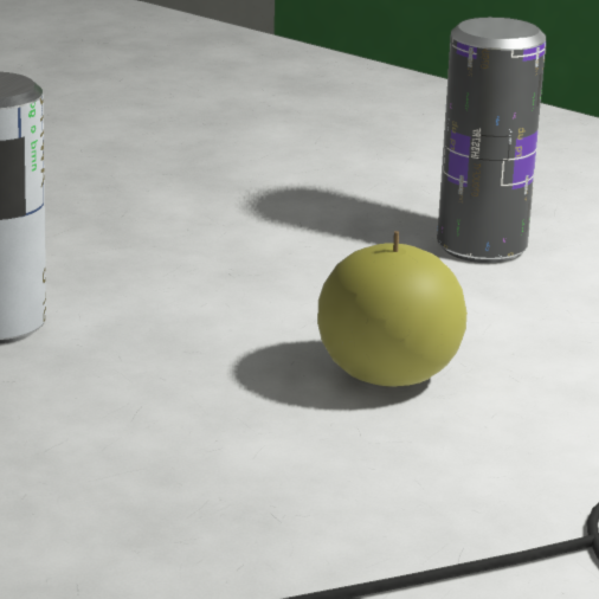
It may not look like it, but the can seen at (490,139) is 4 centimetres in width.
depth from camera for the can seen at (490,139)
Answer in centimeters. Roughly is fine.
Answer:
The can seen at (490,139) is at a depth of 82 centimetres.
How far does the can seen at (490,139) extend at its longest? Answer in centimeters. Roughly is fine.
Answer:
The true length of the can seen at (490,139), not its pixel size, is 11 centimetres.
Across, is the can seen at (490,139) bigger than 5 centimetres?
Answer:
No
